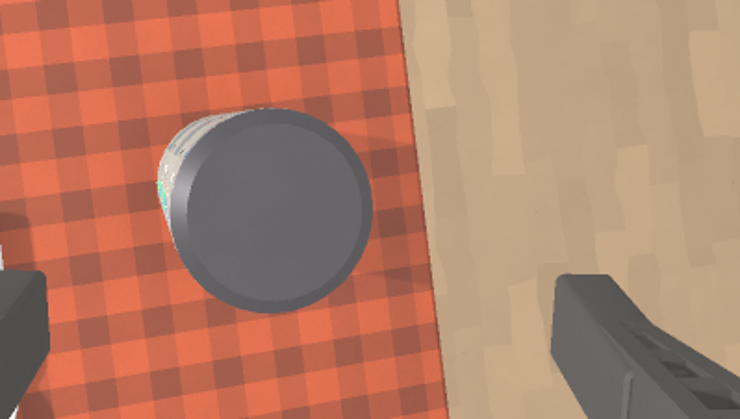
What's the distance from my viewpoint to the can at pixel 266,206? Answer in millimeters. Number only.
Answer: 223
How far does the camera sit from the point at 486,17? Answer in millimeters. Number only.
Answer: 1056
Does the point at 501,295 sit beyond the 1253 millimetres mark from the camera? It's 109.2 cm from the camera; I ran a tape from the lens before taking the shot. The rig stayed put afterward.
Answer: no
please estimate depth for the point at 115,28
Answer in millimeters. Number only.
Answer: 336
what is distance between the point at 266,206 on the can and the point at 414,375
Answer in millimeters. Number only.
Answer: 178
